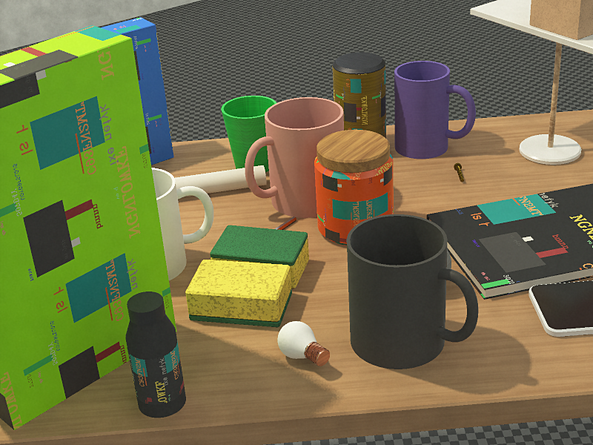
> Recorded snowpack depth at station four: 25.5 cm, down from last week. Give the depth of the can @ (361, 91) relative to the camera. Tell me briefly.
The z-distance from the camera to the can @ (361, 91) is 116.6 cm.
